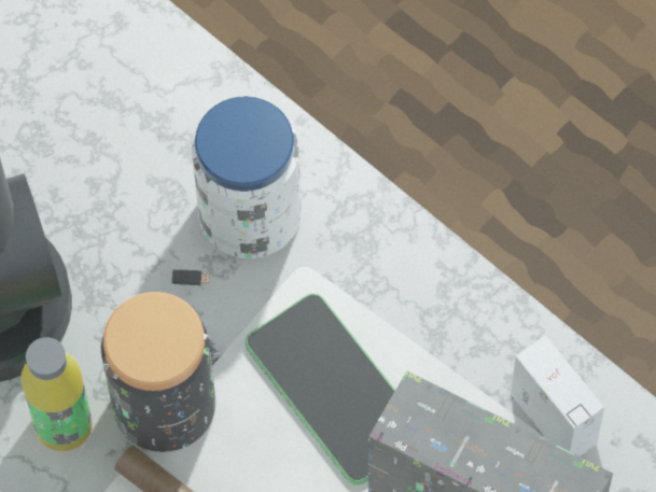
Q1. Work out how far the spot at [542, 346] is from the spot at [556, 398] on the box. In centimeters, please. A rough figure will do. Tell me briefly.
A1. Just about 5 cm.

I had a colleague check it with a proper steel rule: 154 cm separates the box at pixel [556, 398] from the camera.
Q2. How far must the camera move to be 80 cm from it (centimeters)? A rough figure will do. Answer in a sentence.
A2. That comes to 74 cm.

